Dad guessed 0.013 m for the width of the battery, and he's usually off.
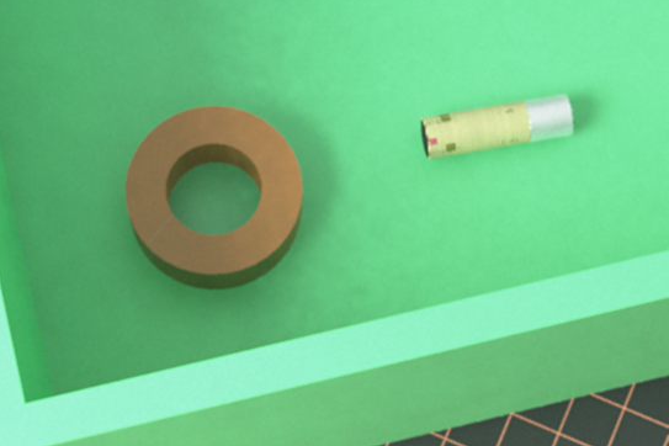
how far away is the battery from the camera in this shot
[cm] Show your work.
Actual size: about 1.4 cm
Opposite edges: (494, 106), (501, 146)
Size in the image = sqrt((501 - 494)^2 + (146 - 106)^2) = 41 px
Focal length: about 1870 px
Distance = focal length * actual size / size in the image = 1870 * 1.4 / 41 = 63.9 cm
